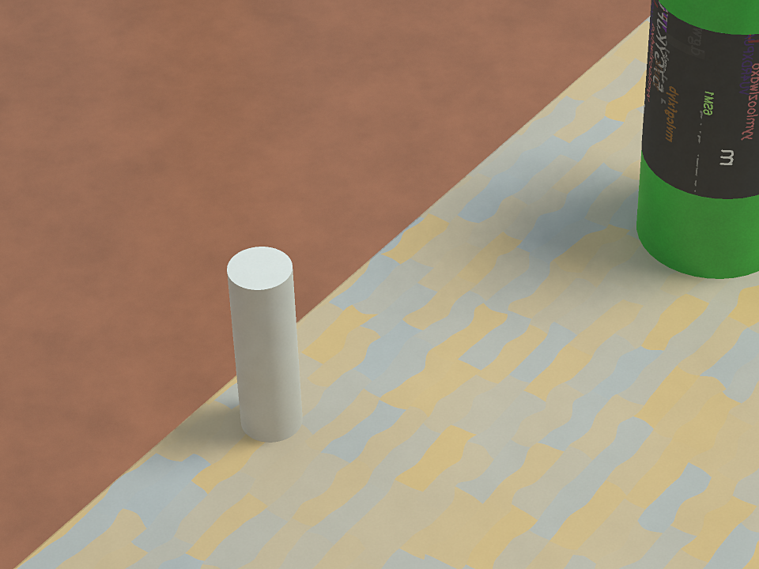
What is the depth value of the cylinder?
0.777 meters
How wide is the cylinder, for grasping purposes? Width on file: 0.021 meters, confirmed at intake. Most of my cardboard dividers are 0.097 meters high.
0.021 meters
